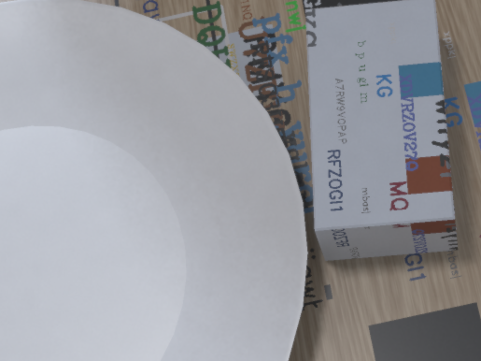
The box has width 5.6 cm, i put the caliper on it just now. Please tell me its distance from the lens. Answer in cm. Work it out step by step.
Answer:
True size ≈ 5.6 cm, as given
Edges: (311, 135), (446, 123)
Apparent size = sqrt((446 - 311)^2 + (135 - 123)^2) = 136 px
Focal length ≈ 1390 px
Distance from the camera = focal length * true size / apparent size = 1390 * 5.6 / 136 = 57.2 cm
